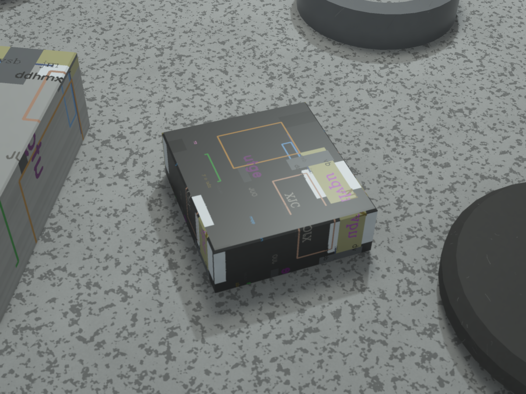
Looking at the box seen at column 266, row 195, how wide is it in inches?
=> 3
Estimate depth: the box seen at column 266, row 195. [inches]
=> 12.7
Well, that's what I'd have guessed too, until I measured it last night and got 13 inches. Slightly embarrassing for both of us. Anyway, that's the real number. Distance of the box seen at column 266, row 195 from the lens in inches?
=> 13
